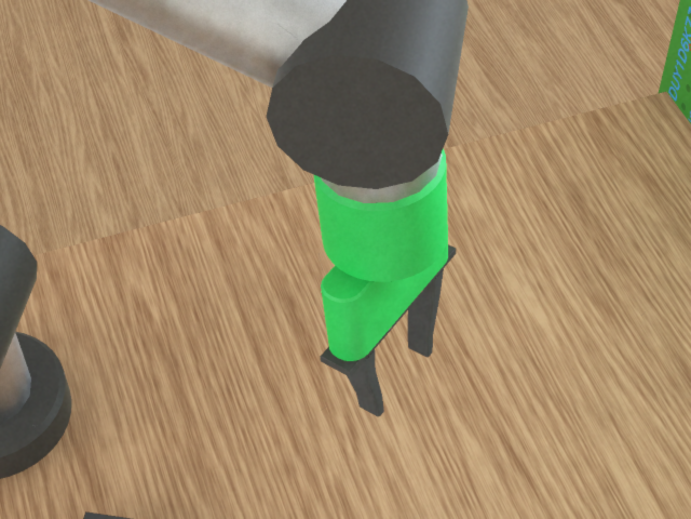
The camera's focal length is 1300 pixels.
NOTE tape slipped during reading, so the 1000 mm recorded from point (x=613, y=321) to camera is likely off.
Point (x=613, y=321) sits 1040 mm from the camera.
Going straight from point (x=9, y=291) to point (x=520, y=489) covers 390 mm.
